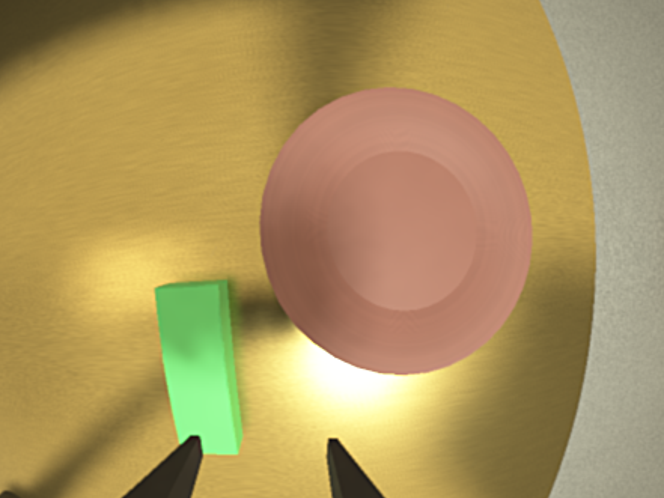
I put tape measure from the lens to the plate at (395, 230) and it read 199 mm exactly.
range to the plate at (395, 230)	199 mm
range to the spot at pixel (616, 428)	1144 mm
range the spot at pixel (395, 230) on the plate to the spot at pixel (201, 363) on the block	140 mm
